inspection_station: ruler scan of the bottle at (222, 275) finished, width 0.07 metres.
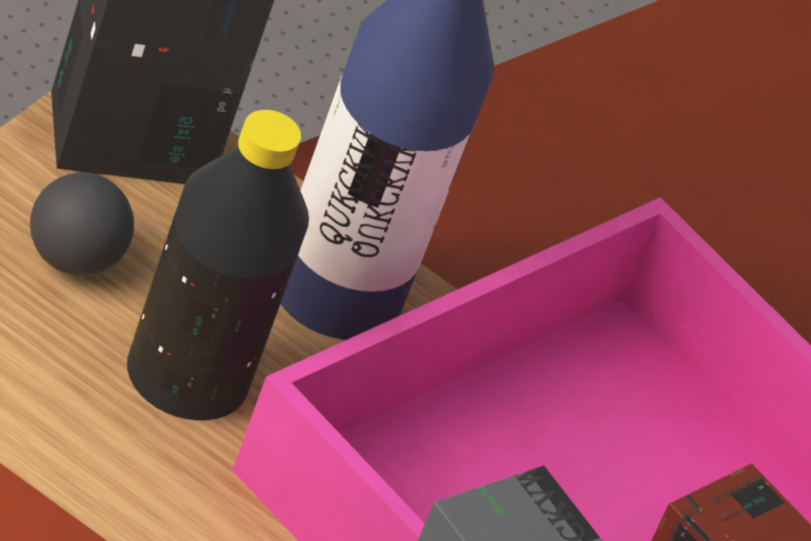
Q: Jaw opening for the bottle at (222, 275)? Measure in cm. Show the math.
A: Actual size = 7.0 cm (given)
Answer: 7.0 cm
